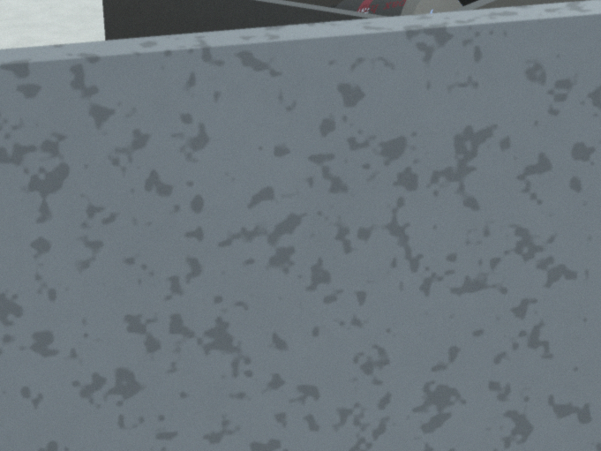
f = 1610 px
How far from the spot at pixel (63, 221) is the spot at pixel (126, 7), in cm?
52.9 centimeters
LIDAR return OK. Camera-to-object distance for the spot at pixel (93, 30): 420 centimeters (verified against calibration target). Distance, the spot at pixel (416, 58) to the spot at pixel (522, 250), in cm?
9 centimeters
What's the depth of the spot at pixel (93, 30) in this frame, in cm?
420 centimeters
